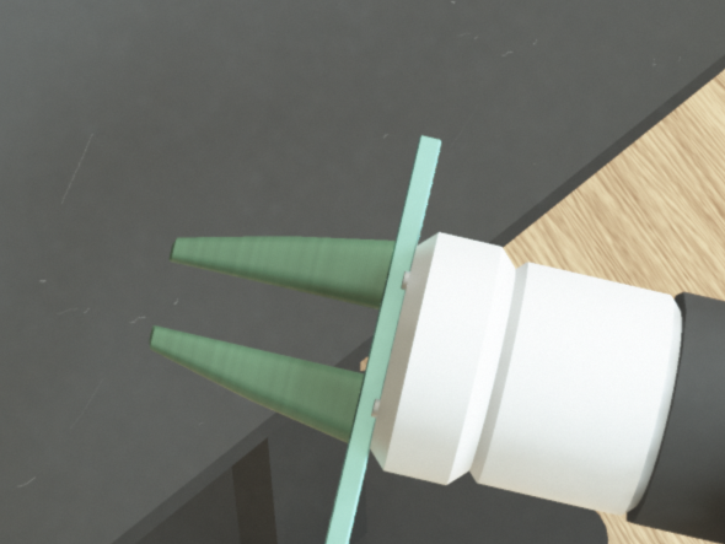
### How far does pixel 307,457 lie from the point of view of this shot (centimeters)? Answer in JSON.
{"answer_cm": 79.4}

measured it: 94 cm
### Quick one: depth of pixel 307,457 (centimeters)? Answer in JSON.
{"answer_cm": 94}

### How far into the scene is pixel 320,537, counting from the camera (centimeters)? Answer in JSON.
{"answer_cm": 99.1}

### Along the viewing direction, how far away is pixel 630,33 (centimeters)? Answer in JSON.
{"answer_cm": 95.7}

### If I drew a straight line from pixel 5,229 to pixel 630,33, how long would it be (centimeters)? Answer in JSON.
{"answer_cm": 40.4}

